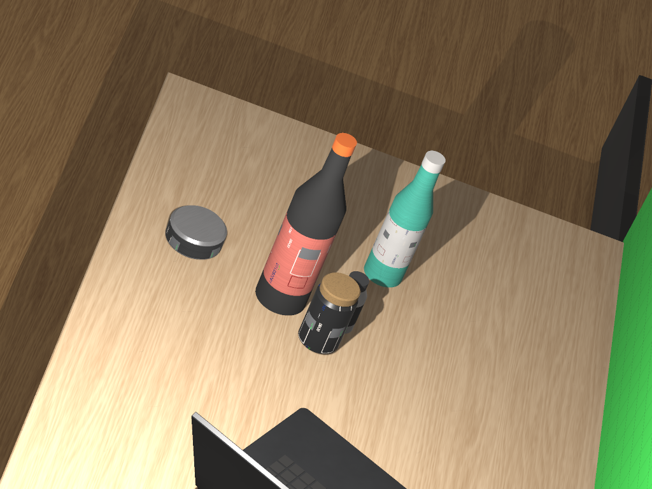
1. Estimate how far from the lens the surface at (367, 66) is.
5.13 m
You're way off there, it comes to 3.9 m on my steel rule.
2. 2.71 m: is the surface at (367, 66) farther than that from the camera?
Yes
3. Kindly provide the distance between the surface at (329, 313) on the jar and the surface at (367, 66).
1.47 m
